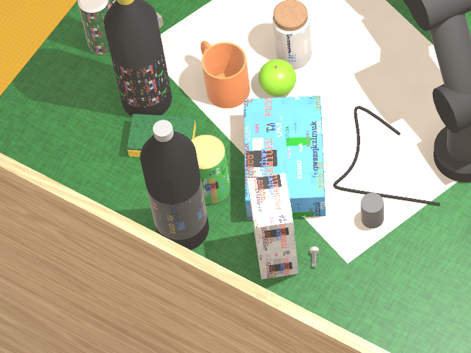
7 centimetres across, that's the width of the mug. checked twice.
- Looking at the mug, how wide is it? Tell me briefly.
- The width of the mug is 7 centimetres.
